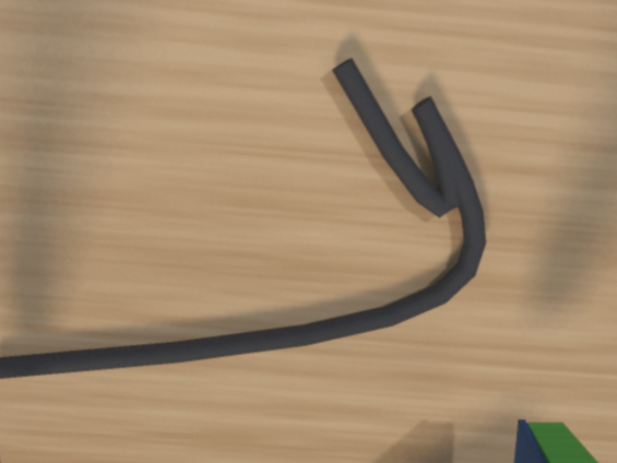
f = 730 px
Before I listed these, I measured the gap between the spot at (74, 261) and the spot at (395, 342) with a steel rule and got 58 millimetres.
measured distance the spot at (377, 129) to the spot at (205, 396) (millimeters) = 58
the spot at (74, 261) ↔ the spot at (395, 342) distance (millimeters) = 58
